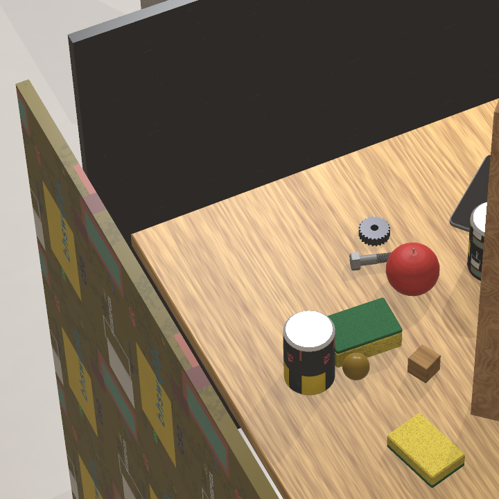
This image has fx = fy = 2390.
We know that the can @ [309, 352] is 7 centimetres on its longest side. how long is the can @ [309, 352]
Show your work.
True span = 7.0 cm (as stated)
Answer: 7.0 cm
